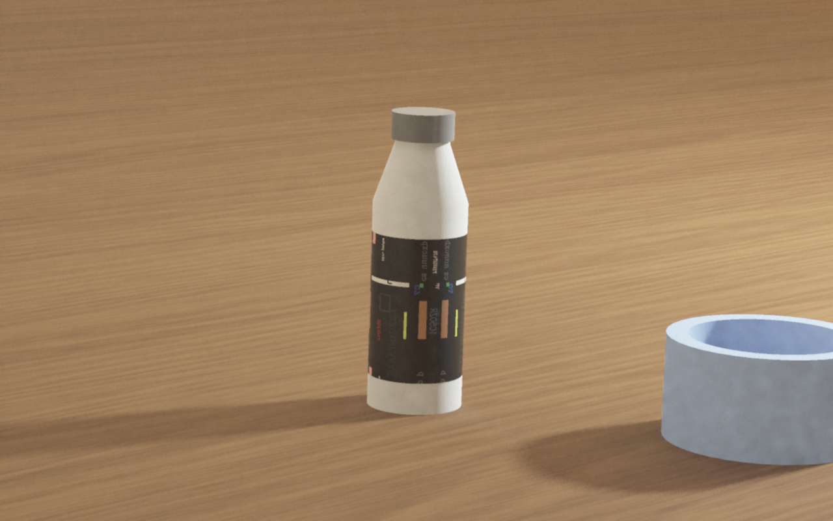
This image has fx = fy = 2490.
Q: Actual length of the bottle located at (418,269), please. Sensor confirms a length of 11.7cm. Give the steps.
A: Physical size ≈ 11.7 cm (your figure)
No estimate is needed, so the answer is 11.7 cm.
